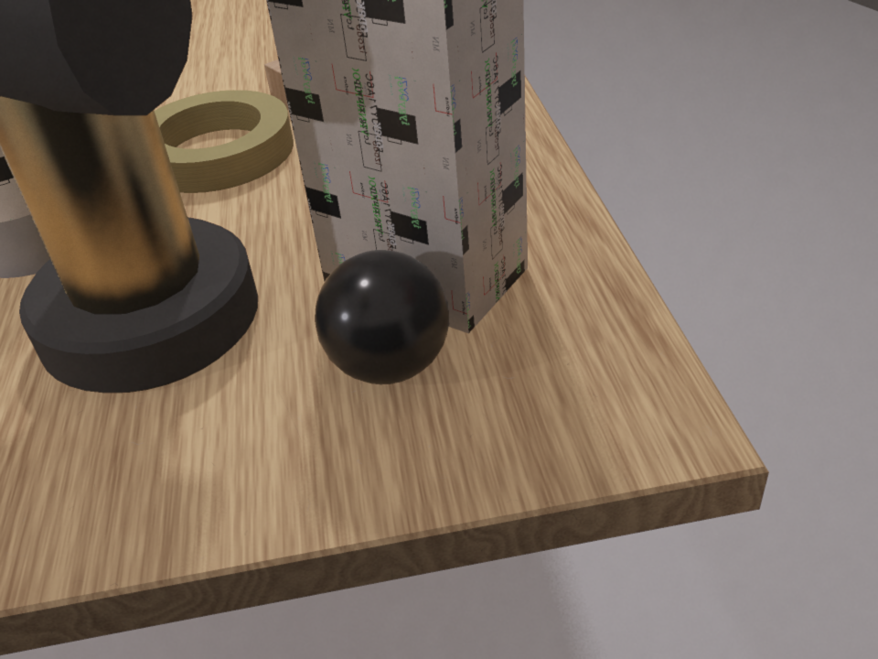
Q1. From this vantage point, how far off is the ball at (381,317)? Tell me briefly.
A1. About 39.4 centimeters from the camera.

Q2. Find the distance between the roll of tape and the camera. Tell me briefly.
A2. 59.3 centimeters or so.

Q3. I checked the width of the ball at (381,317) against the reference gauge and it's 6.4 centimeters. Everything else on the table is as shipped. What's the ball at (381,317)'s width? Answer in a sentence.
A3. You said it's 6.4 centimeters.

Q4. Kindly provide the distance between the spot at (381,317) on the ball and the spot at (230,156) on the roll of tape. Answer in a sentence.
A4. It comes to 25.9 centimeters.

